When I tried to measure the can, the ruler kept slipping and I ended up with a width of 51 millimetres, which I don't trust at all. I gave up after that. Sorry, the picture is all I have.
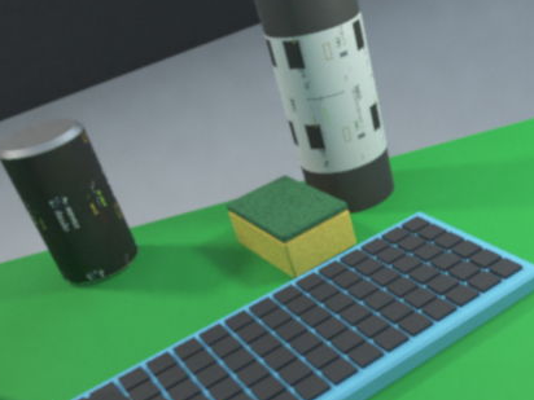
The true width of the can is 64 millimetres.
